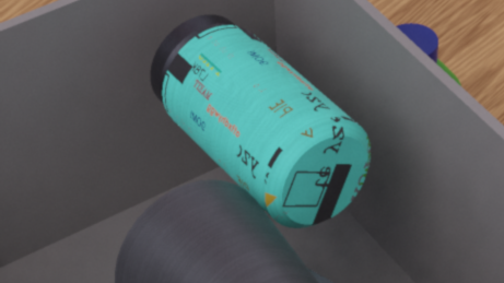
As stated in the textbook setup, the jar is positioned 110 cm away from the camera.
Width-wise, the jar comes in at 8.4 cm.
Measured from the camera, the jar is 110 cm away.
